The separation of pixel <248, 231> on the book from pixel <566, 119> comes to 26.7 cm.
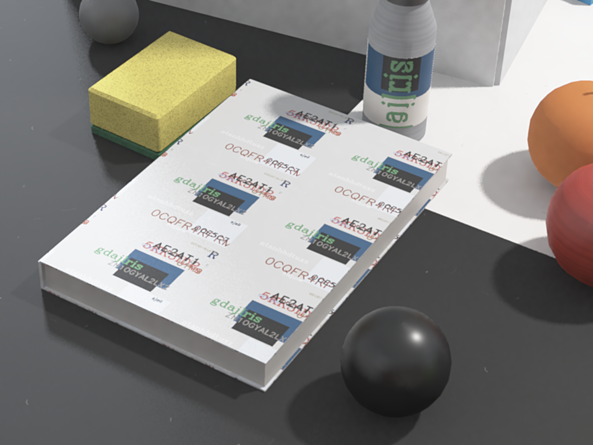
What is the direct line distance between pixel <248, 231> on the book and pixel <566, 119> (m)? 0.267 metres
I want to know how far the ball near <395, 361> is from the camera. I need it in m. 0.938 metres
